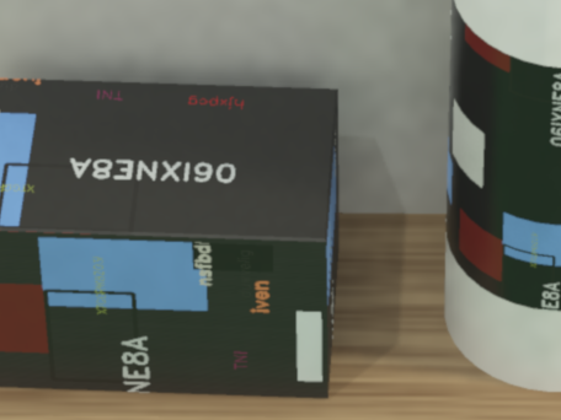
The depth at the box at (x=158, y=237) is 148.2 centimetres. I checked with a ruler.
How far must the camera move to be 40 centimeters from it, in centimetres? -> 108.2
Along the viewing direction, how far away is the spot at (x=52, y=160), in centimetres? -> 151.1
